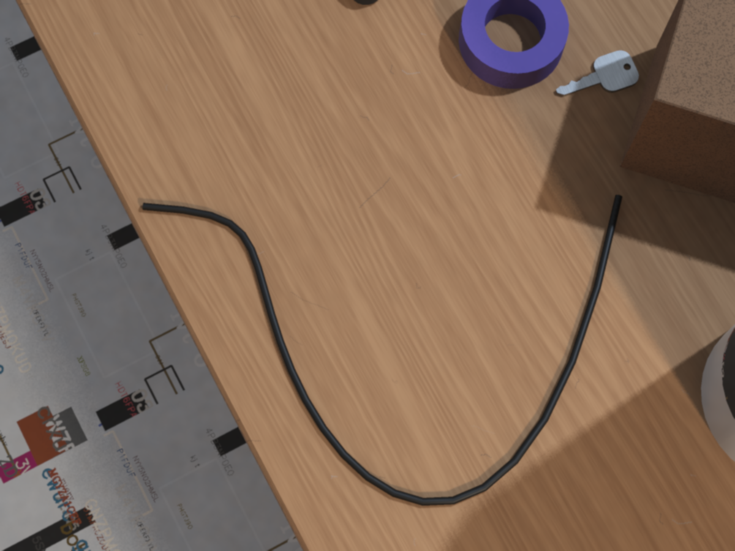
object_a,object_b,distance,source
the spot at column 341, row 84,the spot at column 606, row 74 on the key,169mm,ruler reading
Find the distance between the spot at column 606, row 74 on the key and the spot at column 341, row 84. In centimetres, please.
16.9
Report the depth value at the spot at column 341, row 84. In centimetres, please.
88.4
